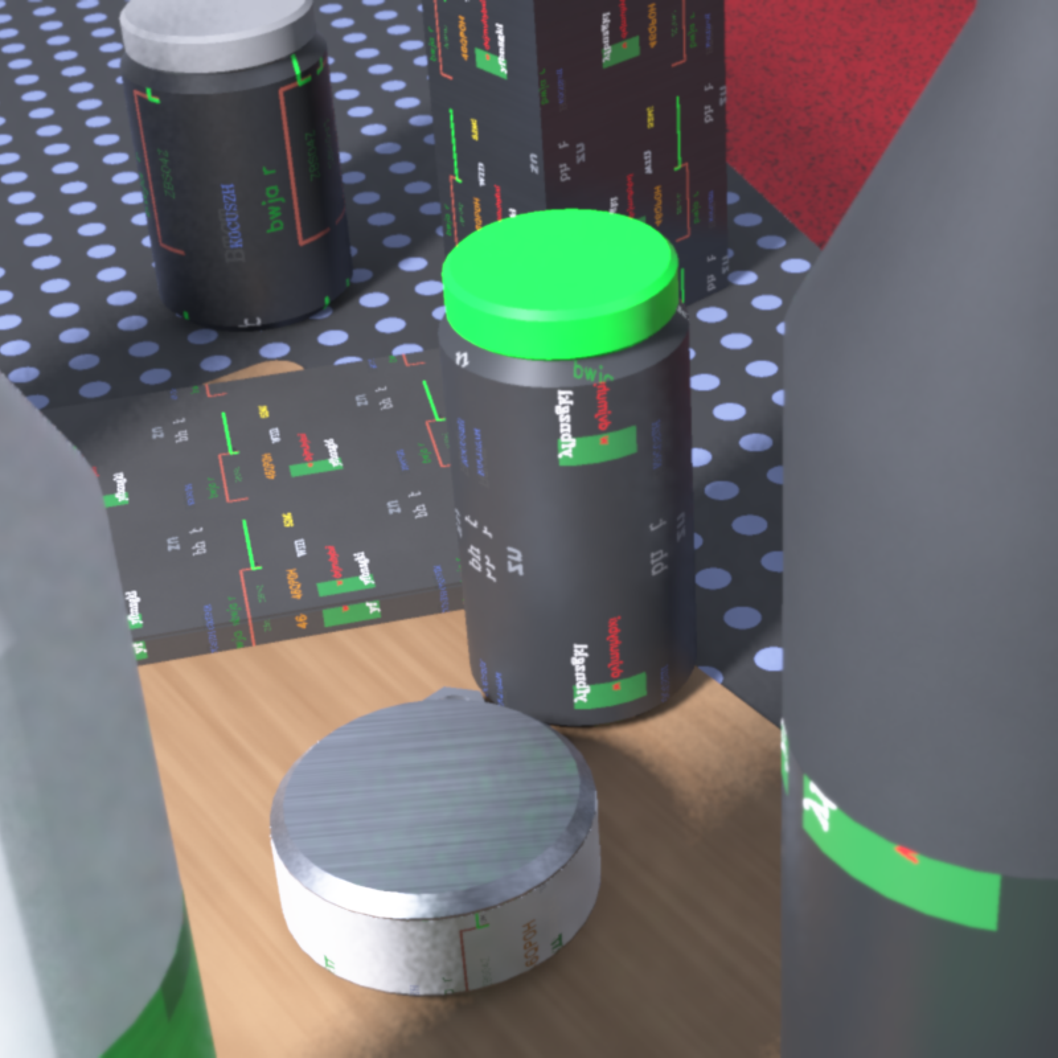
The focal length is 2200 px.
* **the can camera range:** 55.1cm.
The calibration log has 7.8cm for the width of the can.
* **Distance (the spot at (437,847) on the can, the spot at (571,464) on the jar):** 10.2cm.
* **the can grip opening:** 7.8cm.
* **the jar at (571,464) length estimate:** 14cm.
